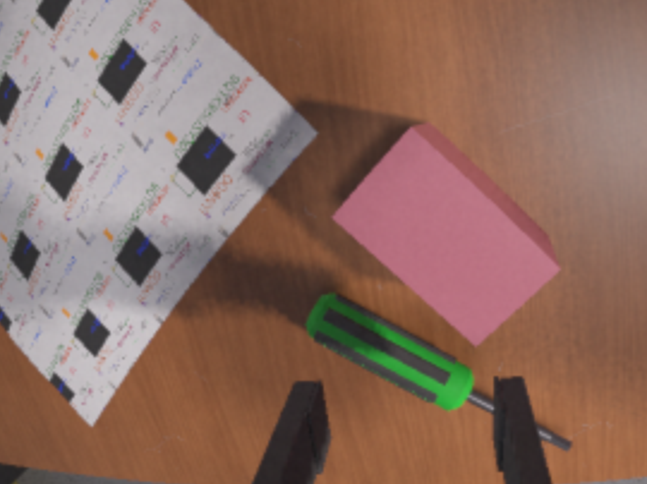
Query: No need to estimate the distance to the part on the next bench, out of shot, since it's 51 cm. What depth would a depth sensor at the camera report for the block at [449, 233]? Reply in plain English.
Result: Looks like 14.5 cm.
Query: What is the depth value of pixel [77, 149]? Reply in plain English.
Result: Around 22.7 cm.
